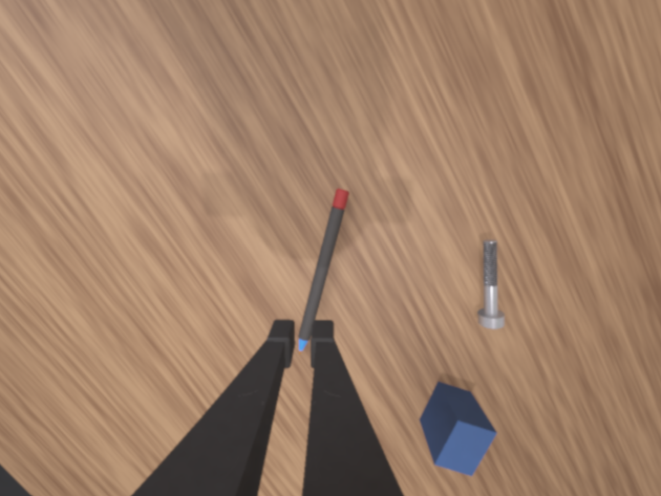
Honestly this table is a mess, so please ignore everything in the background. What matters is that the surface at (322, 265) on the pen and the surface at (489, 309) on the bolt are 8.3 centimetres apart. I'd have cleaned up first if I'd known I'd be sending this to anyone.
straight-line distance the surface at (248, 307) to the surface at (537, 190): 15.2 centimetres
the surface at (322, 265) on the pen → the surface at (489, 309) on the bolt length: 8.3 centimetres
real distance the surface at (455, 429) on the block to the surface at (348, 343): 6.1 centimetres
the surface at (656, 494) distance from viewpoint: 15.4 centimetres
